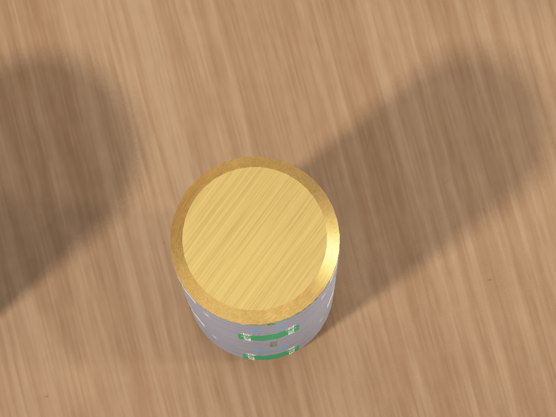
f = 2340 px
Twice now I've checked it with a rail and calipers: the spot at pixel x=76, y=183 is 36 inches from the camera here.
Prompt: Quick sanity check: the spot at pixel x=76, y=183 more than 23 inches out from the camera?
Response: Yep

